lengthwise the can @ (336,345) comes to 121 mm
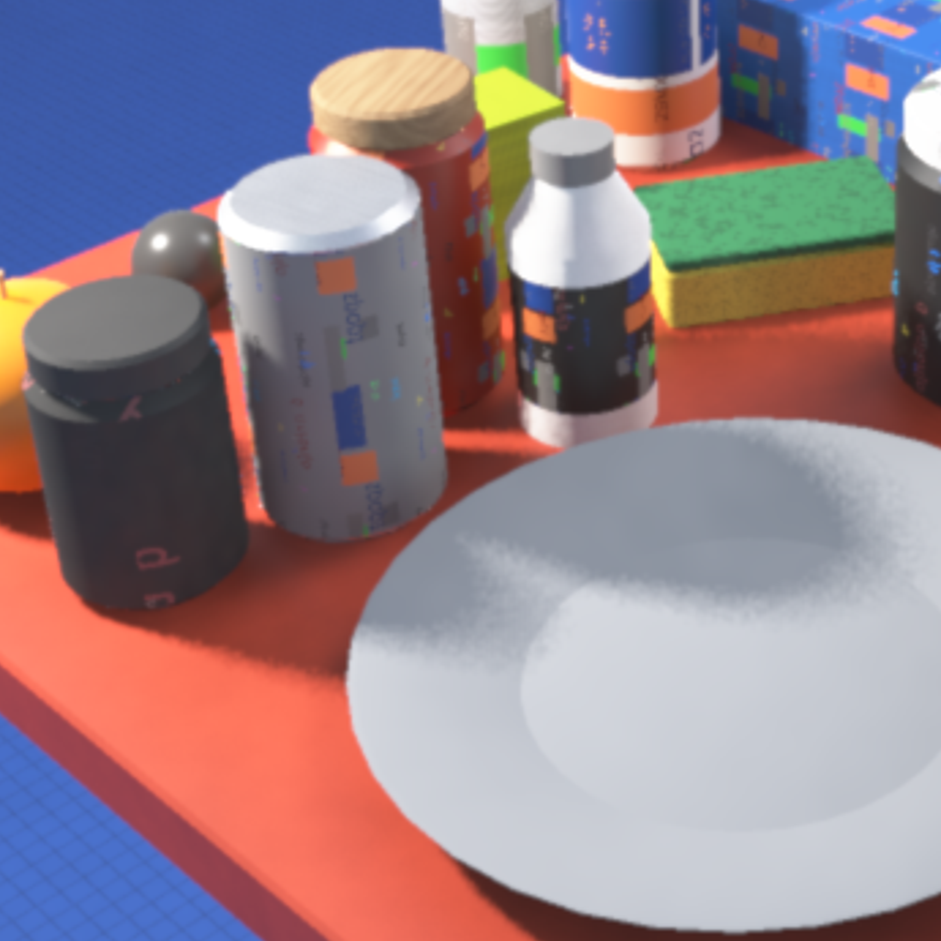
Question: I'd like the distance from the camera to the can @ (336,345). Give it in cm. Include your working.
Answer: True size ≈ 12.1 cm (as stated)
Edge pixels: (312, 157), (360, 539)
Size in pixels = √((360 − 312)² + (539 − 157)²) = 385 px
Focal length ≈ 2250 px
Depth = focal length × true size / size in pixels = 2250 × 12.1 / 385 = 70.7 cm
